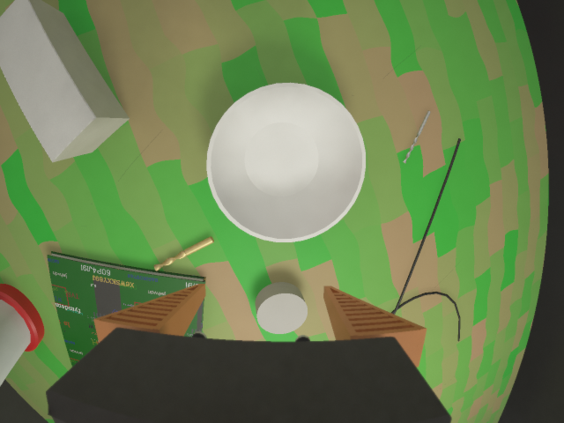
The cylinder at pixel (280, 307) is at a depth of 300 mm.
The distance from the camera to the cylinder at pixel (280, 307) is 300 mm.
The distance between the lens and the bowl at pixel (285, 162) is 276 mm.
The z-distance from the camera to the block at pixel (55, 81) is 157 mm.
